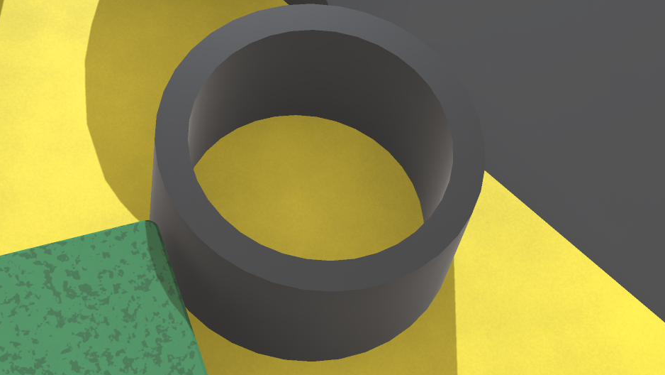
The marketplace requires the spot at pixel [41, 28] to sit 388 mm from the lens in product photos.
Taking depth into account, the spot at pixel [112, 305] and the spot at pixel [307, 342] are 60 mm apart.
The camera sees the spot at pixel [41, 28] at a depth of 535 mm.
